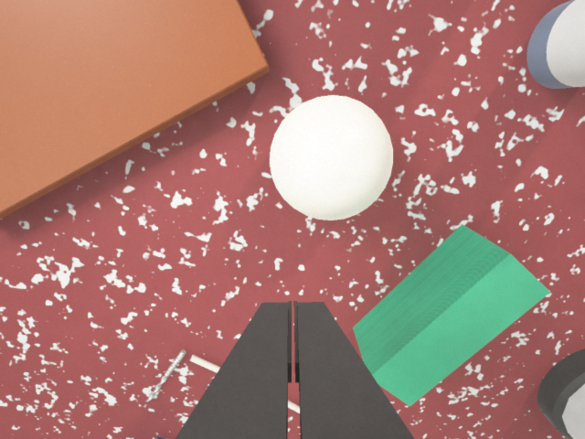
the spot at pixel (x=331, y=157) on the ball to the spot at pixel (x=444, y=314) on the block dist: 122 millimeters.
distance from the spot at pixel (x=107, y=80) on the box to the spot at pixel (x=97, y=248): 117 millimeters.
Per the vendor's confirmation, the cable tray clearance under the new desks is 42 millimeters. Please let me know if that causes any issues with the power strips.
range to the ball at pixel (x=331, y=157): 140 millimeters.
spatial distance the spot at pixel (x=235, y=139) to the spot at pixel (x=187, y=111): 35 millimeters.
